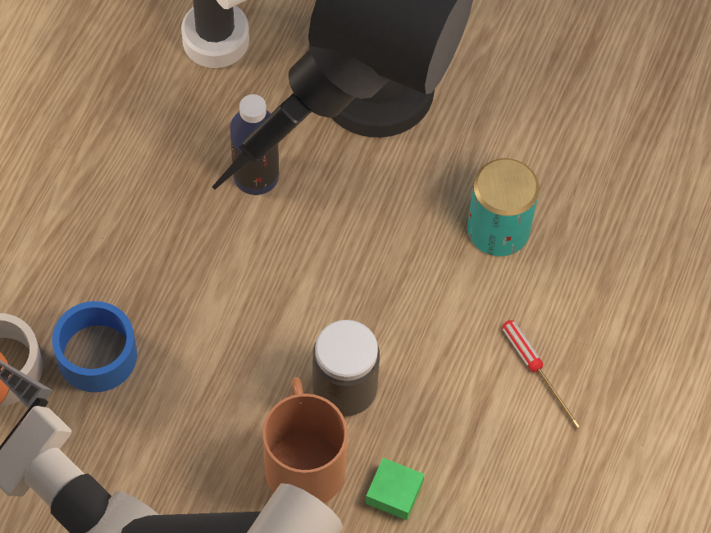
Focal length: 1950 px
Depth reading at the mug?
The camera is 2.17 m from the mug.
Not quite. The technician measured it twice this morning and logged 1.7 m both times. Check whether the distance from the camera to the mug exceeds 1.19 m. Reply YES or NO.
YES.
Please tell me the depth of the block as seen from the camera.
The depth is 1.66 m.
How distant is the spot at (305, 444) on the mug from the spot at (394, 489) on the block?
It comes to 0.09 m.
